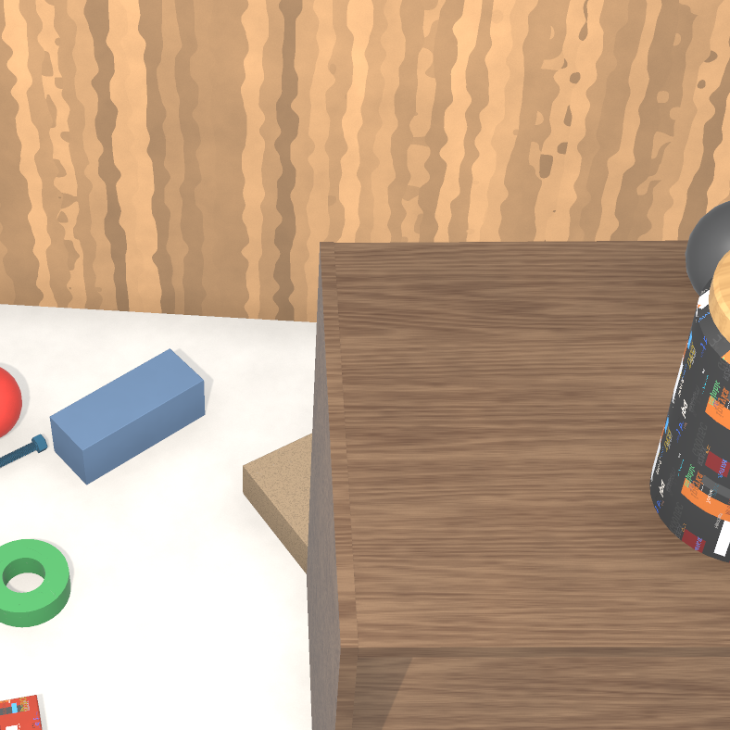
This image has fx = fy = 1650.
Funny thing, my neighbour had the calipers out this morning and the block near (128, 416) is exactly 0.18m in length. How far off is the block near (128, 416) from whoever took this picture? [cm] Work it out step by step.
Physical size = 18.0 cm (your figure)
Endpoints: (59, 455), (197, 374)
Size in pixels = √((197 − 59)² + (455 − 374)²) = 160 px
Distance = focal length × physical size ÷ size in pixels = 1650 × 18.0 ÷ 160 = 185.6 cm
